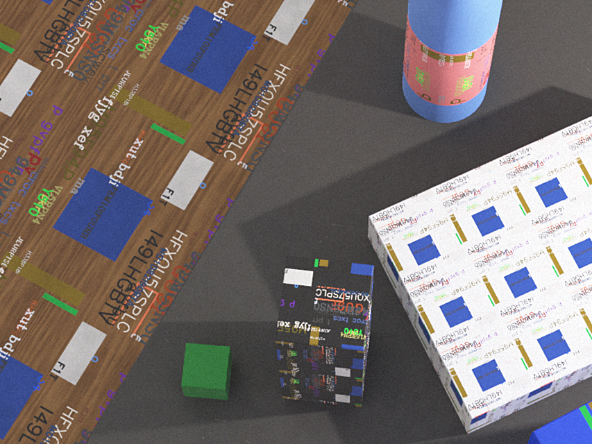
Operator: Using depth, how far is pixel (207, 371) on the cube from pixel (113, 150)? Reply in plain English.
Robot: Between pixel (207, 371) on the cube and pixel (113, 150), the distance is 0.86 m.
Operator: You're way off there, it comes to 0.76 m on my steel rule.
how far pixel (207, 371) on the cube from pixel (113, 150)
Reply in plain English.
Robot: In the real scene, pixel (207, 371) on the cube and pixel (113, 150) are separated by 0.76 m, point to point.
